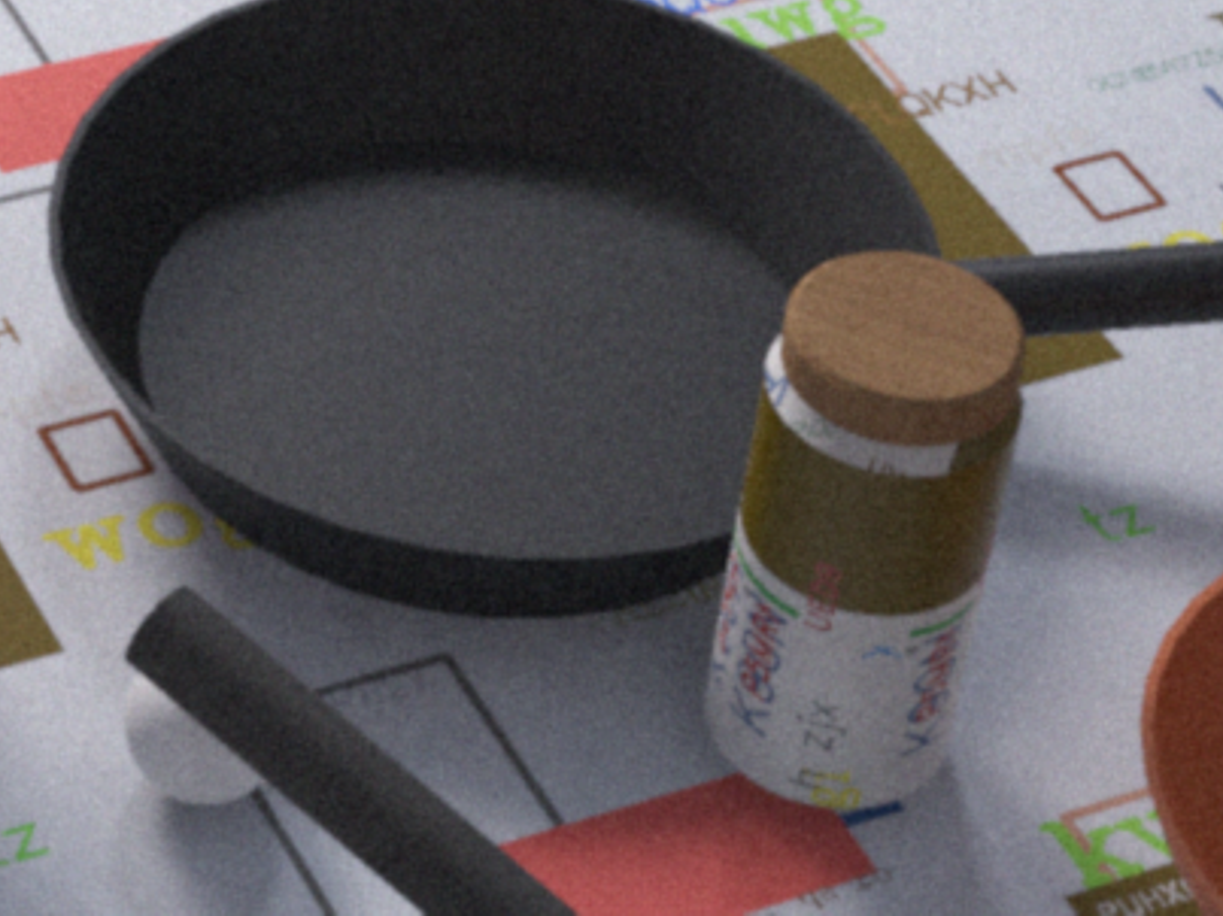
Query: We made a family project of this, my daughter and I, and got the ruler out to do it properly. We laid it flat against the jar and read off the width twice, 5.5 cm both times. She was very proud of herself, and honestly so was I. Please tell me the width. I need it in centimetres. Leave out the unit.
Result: 5.5
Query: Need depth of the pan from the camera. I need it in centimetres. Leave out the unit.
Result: 125
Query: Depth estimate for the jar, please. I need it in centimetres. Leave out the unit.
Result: 105.7
